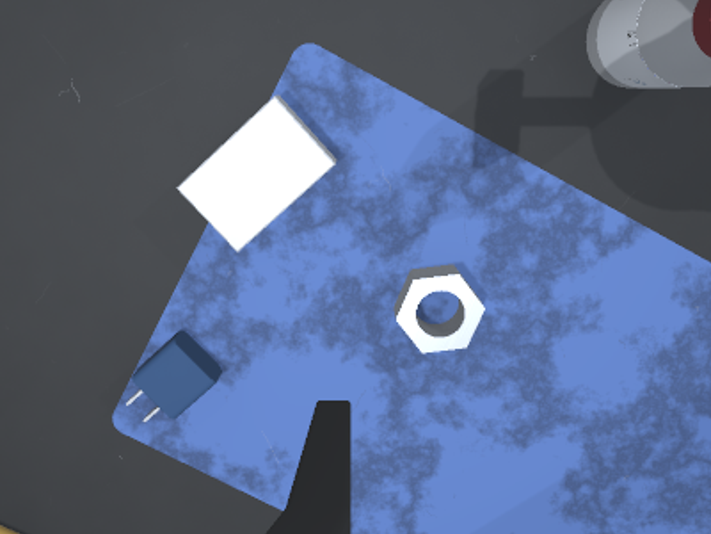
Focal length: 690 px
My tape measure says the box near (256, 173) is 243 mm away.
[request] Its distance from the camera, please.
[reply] 243 mm
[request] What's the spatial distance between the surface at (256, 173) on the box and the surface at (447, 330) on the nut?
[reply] 93 mm
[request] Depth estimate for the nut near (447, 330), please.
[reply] 266 mm
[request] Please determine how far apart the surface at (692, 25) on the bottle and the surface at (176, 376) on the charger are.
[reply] 205 mm
